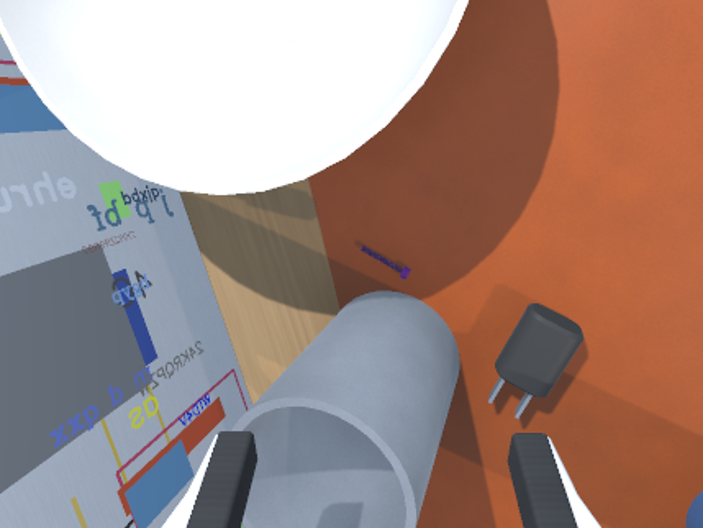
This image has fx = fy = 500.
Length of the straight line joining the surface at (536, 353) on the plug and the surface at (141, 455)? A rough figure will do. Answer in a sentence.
The Euclidean distance from the surface at (536, 353) on the plug to the surface at (141, 455) measures 0.41 m.

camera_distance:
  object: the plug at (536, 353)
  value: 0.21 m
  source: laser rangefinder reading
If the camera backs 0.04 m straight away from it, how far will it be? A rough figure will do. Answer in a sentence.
It works out to 0.25 m.

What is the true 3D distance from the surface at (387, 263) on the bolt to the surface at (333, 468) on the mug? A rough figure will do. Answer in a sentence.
The segment joining the surface at (387, 263) on the bolt and the surface at (333, 468) on the mug has a length of 0.09 m.

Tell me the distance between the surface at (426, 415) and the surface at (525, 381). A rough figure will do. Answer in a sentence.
A straight line from the surface at (426, 415) to the surface at (525, 381) would be 0.06 m long.

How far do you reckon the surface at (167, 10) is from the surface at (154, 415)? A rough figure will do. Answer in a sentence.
Measured in 3D, the distance from the surface at (167, 10) to the surface at (154, 415) is 0.41 m.

